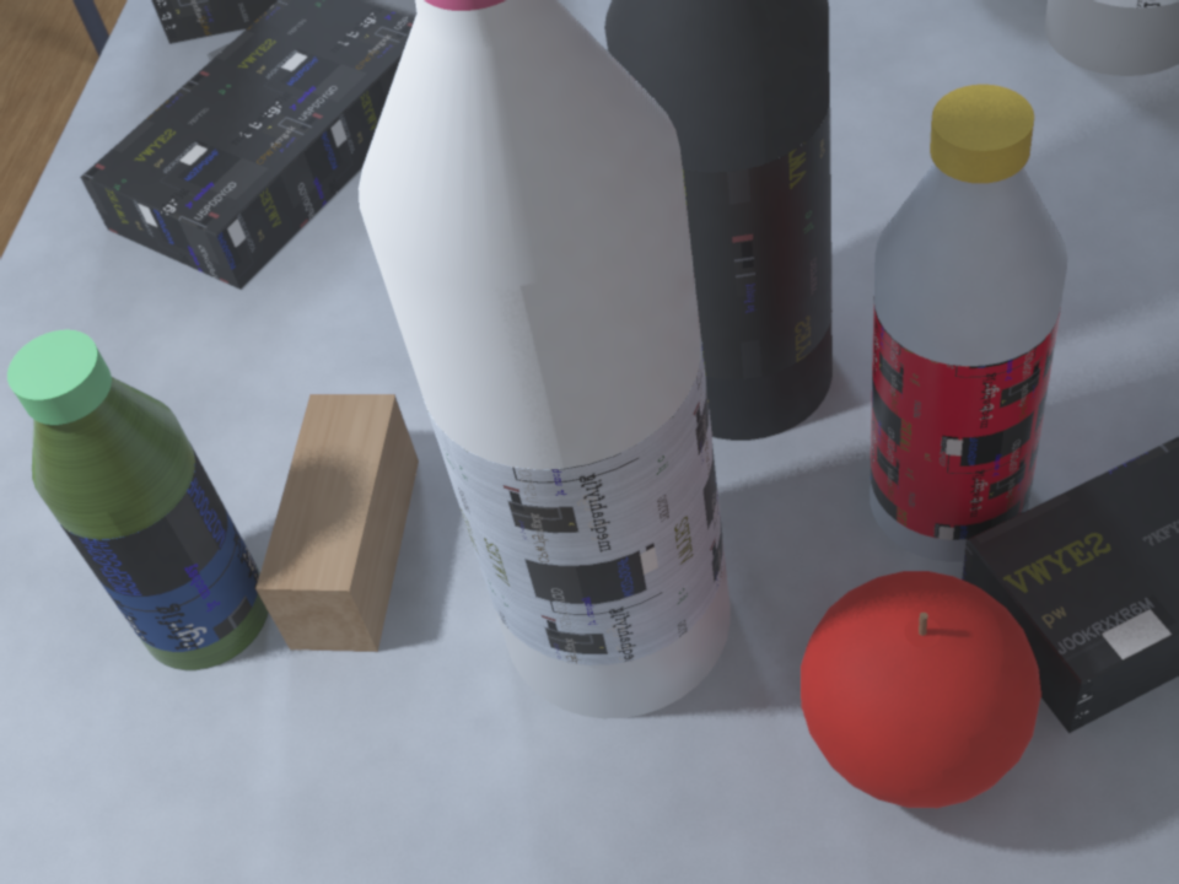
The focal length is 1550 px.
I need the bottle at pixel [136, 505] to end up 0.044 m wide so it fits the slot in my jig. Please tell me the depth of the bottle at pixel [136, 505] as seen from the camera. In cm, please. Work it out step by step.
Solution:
Physical span ≈ 5.2 cm
Endpoints: (71, 540), (196, 456)
Span in pixels = √((196 - 71)² + (540 - 456)²) = 151 px
Depth = focal length · physical span / span in pixels = 1550 · 5.2 / 151 = 53.4 cm
